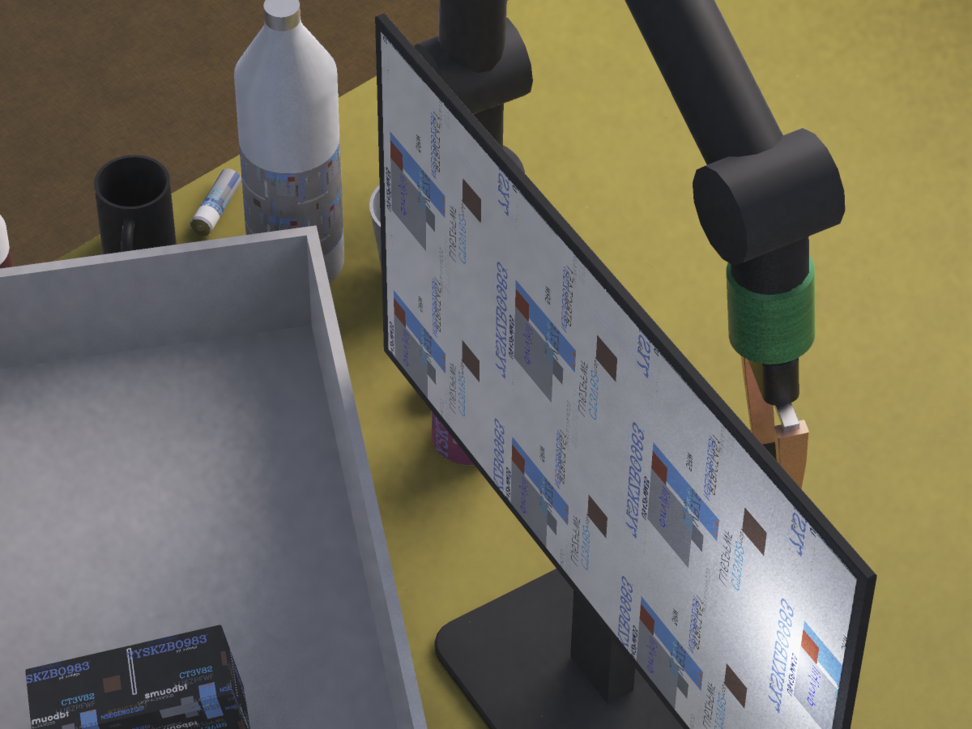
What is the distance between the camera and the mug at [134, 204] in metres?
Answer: 2.79m
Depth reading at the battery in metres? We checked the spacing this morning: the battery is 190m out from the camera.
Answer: I think there's been a mix-up: it looks like 2.8m, not 190m.
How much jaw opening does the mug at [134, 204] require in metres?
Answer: 0.07m
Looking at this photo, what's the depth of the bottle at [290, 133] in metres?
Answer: 2.6m
